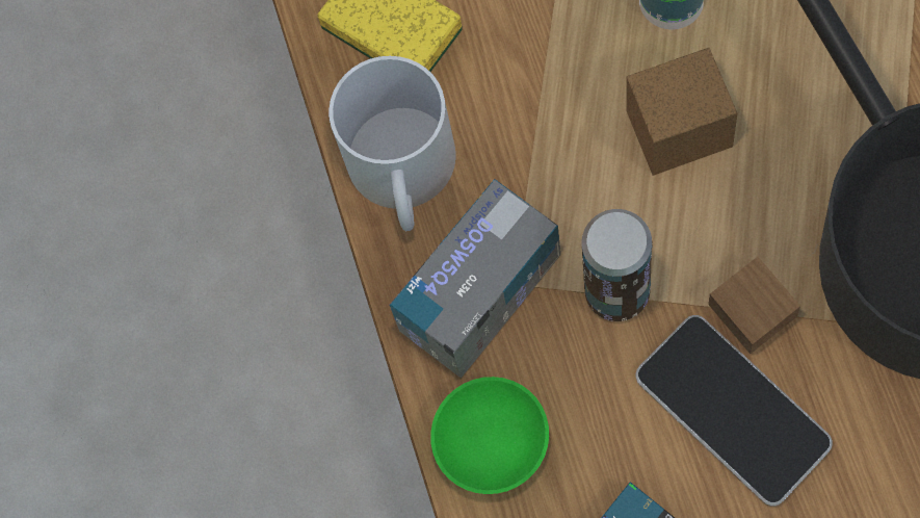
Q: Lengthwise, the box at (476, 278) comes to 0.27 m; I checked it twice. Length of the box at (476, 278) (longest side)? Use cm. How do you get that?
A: Actual size = 27.0 cm, as given
There's nothing to calculate: the length is 27.0 cm.
